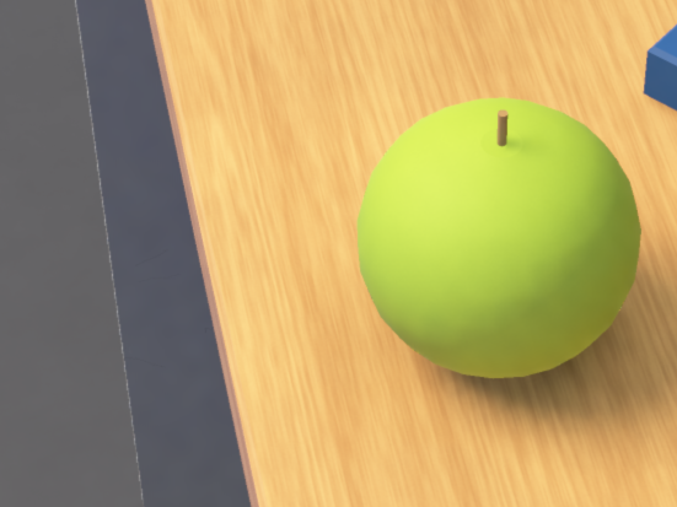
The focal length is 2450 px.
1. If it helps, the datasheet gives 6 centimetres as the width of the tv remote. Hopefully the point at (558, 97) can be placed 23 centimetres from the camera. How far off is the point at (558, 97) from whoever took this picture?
72 centimetres.
